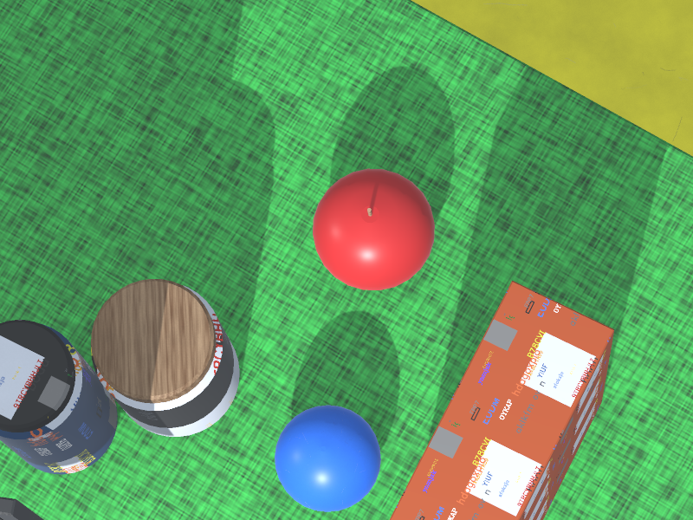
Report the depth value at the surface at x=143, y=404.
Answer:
About 1.41 metres.
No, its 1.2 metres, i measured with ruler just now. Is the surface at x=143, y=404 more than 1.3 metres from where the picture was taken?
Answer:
Nope.
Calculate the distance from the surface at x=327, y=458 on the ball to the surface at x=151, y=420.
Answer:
Straight line: 0.1 metres.
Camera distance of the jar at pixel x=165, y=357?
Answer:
Depth: 1.19 metres.
